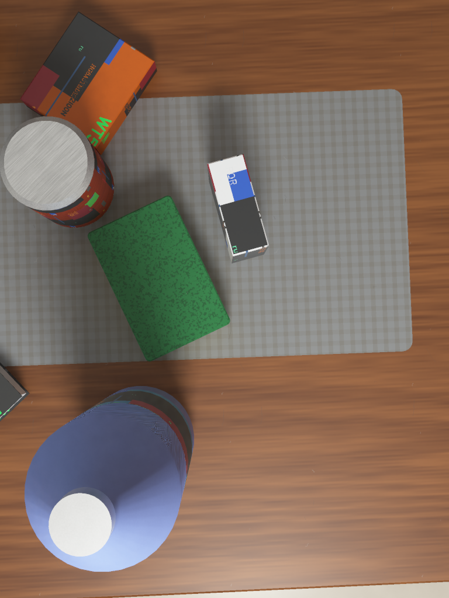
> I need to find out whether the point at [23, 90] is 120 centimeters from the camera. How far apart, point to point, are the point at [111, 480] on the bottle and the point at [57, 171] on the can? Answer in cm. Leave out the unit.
24.9
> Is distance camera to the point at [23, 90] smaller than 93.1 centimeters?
yes
